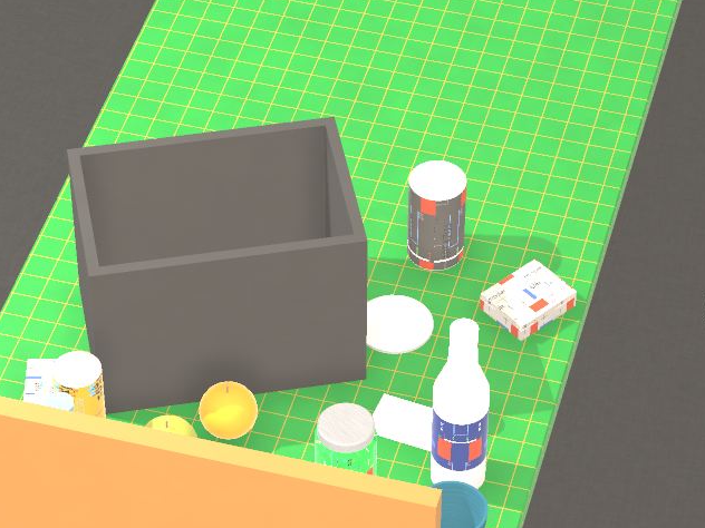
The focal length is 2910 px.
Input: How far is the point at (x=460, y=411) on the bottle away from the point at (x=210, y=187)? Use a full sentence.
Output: Taking depth into account, the point at (x=460, y=411) on the bottle and the point at (x=210, y=187) are 1.4 feet apart.
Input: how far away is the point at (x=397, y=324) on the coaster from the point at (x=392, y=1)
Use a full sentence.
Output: As the crow flies, the point at (x=397, y=324) on the coaster to the point at (x=392, y=1) is 1.9 feet.
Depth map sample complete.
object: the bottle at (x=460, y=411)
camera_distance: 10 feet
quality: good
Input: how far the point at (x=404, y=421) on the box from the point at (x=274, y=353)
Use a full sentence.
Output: The straight-line distance between the point at (x=404, y=421) on the box and the point at (x=274, y=353) is 0.5 feet.
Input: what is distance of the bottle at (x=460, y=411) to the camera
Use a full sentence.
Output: The distance between the lens and the bottle at (x=460, y=411) is 10 feet.
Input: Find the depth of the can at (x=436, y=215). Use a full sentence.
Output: The z-distance from the camera to the can at (x=436, y=215) is 10.9 feet.
